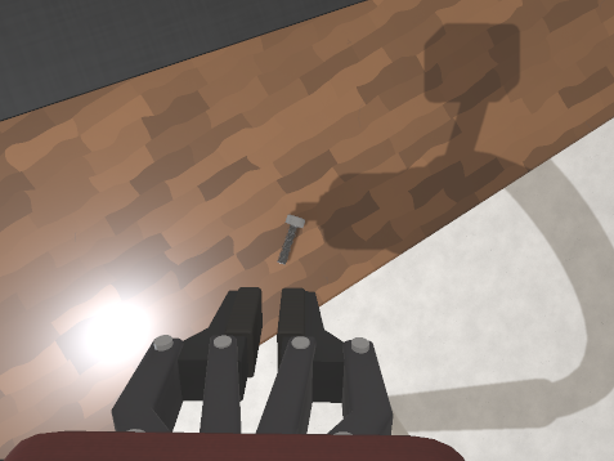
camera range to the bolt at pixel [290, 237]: 232 millimeters
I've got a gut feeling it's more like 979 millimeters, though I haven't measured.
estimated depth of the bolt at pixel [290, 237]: 232 millimeters
